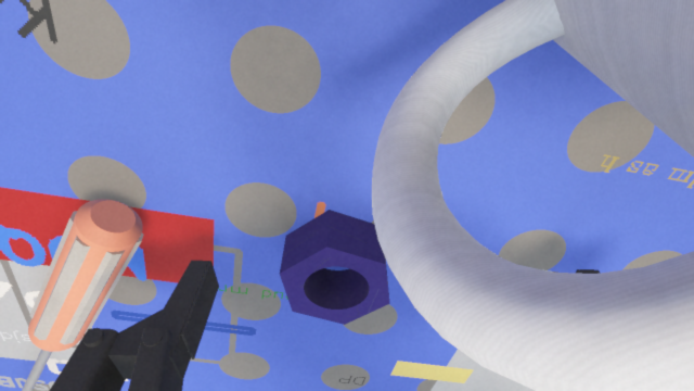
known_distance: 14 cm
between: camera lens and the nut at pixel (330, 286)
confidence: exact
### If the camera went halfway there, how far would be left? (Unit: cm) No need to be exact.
7 cm

